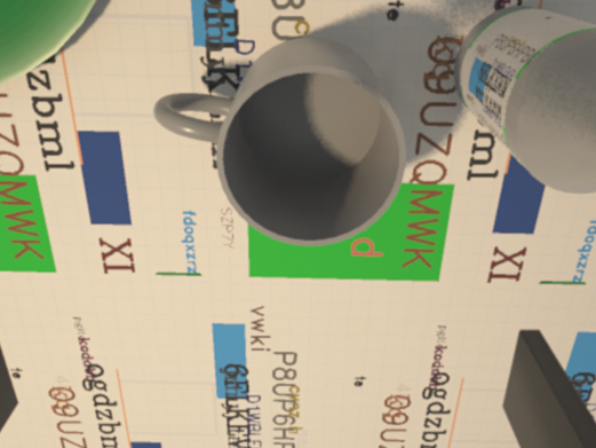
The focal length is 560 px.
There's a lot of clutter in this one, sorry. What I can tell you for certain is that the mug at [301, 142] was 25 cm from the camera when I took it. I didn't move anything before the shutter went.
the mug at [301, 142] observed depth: 25 cm
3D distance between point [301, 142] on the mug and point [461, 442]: 21.3 cm
